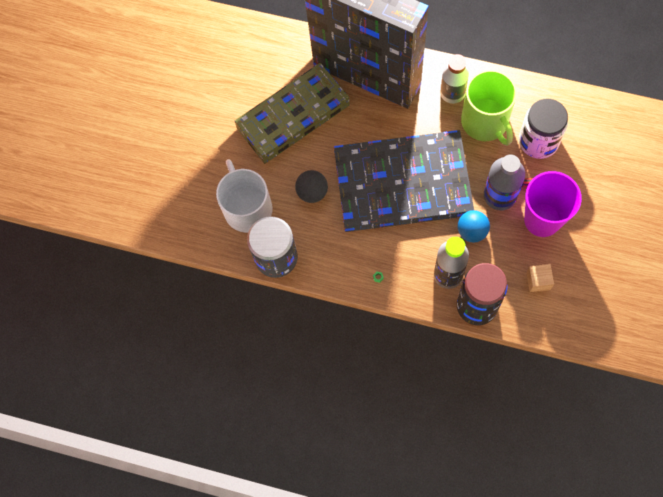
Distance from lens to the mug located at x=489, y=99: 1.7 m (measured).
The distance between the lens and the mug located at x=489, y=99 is 1.7 m.
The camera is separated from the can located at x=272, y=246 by 1.52 m.
